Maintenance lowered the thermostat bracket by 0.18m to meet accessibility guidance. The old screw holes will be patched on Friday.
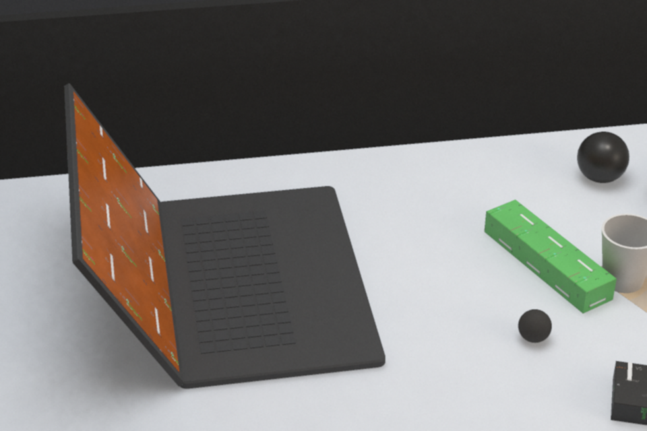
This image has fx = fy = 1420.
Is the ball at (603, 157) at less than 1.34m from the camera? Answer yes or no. No.
